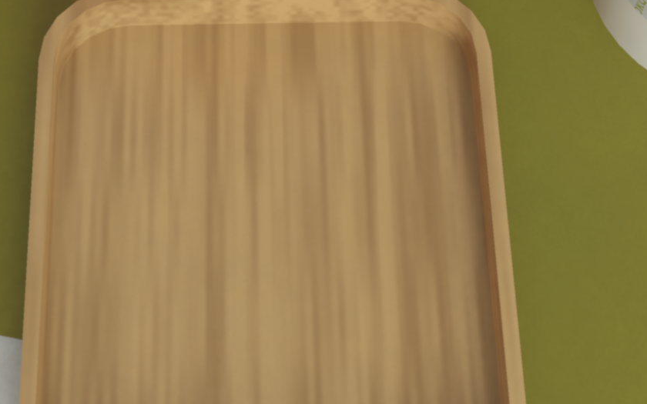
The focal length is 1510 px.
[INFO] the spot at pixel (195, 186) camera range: 30.8 cm
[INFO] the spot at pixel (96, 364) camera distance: 29 cm
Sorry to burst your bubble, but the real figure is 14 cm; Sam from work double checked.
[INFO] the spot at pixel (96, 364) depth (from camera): 14 cm
